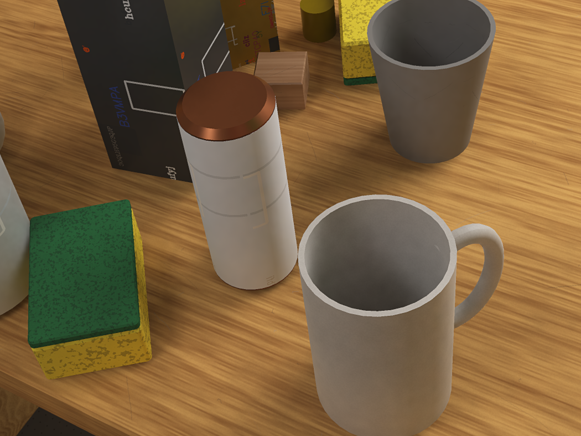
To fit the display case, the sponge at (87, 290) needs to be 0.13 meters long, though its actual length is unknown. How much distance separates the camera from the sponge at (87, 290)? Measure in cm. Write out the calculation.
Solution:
Physical size: about 10.3 cm
Endpoints: (77, 208), (91, 371)
Size in pixels = sqrt((91 - 77)^2 + (371 - 208)^2) = 164 px
Focal length: about 990 px
Distance = focal length * physical size / size in pixels = 990 * 10.3 / 164 = 62.2 cm
